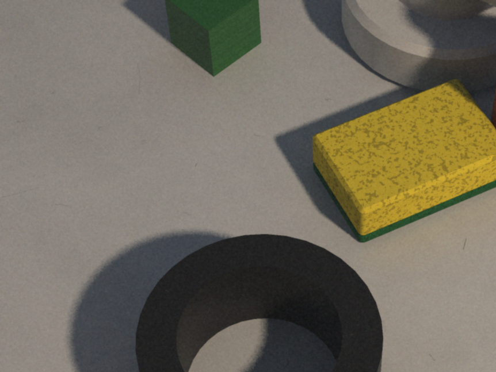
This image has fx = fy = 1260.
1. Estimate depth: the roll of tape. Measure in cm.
61.6 cm
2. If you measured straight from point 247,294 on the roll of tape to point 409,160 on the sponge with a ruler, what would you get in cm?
11.4 cm
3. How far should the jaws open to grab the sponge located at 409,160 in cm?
6.3 cm
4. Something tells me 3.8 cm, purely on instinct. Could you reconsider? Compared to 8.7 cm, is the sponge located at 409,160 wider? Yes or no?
no
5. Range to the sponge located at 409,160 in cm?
65.2 cm
